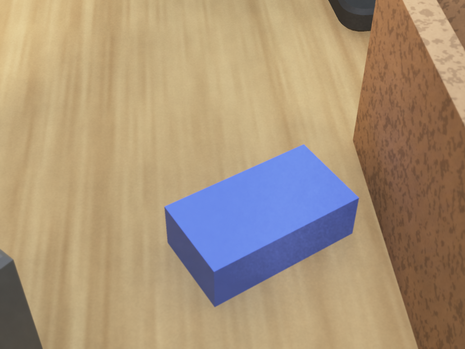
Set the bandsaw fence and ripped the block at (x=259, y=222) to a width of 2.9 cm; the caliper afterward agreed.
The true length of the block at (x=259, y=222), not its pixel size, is 4.8 cm.
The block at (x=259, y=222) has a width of 2.9 cm.
